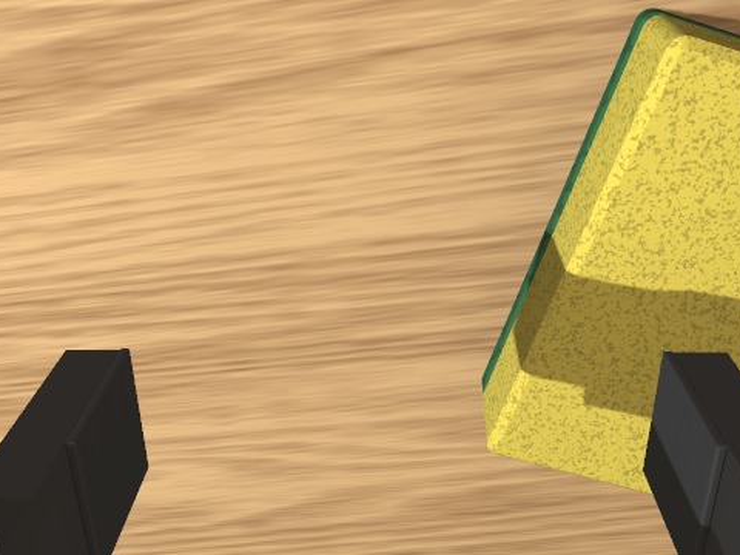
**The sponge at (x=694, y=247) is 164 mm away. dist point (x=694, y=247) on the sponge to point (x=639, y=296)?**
15 mm

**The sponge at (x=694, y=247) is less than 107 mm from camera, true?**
No

